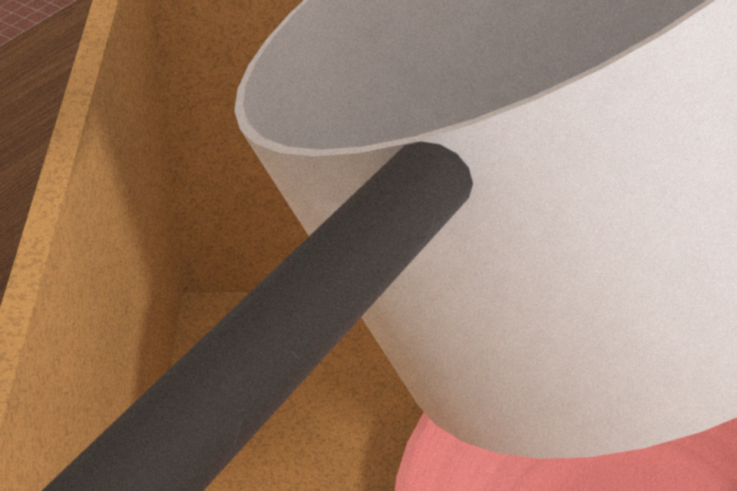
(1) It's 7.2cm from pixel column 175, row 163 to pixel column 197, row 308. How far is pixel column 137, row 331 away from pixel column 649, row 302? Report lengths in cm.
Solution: I get 25.6cm.
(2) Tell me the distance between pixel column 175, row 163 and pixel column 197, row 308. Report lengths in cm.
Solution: It's 7.2cm, as stated.
